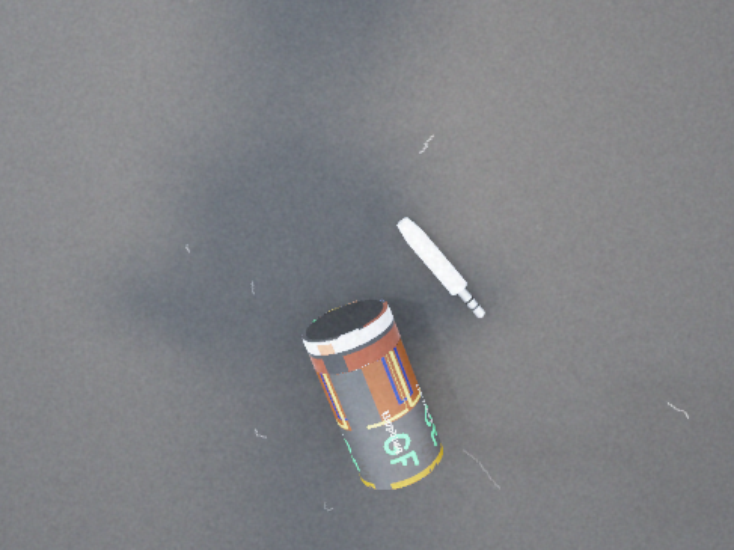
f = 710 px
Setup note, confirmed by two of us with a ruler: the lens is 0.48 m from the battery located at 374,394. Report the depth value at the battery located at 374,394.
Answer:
0.48 m
